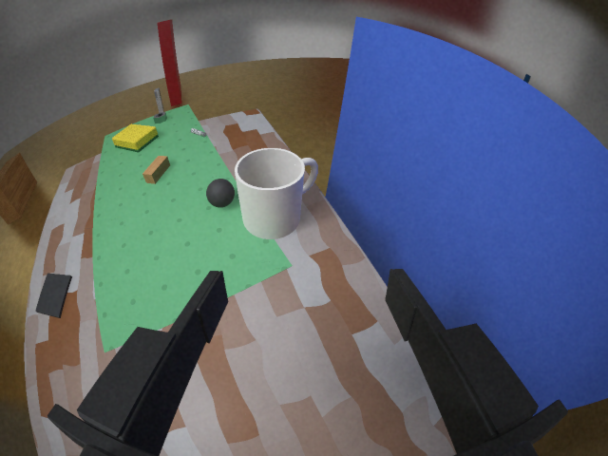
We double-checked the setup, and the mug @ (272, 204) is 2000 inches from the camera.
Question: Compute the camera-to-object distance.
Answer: It looks closer to 10.3 inches, so I'd double-check that 2000 inches.

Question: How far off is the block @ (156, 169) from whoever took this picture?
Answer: It's about 14 inches away.

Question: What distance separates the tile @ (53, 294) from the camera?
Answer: About 8.3 inches from the camera.

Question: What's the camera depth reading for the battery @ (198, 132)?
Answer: 18 inches, roughly.

